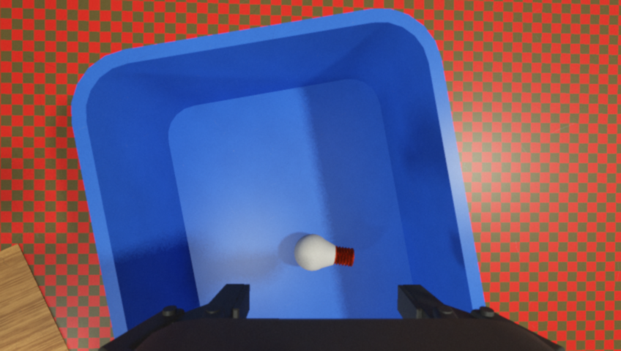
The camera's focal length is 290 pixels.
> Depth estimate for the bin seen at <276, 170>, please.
About 0.222 m.
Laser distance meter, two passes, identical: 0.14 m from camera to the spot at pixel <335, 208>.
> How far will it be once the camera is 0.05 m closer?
0.09 m.
